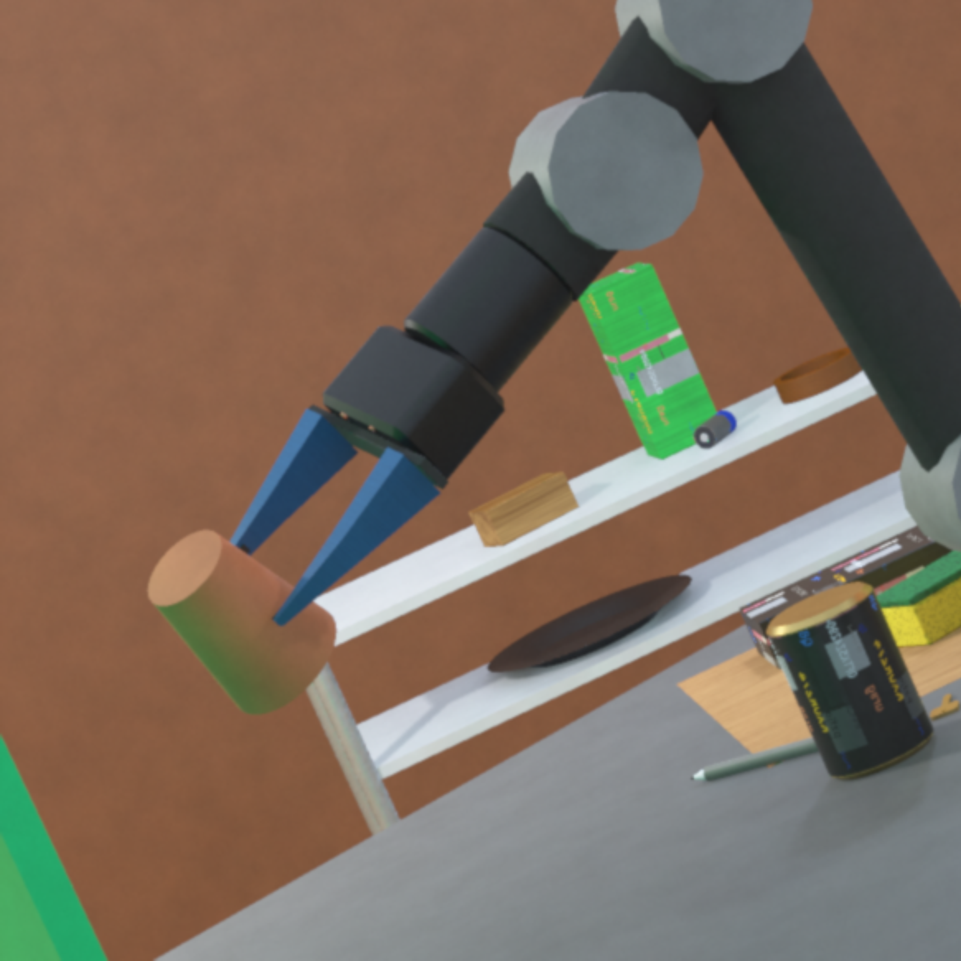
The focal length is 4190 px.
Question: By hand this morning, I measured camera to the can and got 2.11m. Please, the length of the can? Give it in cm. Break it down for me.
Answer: Distance ≈ 211.0 cm (as stated)
Edges: (813, 595), (888, 767)
Span in the image = √((888 - 813)² + (767 - 595)²) = 188 px
True span = distance · span in the image / focal length = 211.0 · 188 / 4190 = 9.5 cm
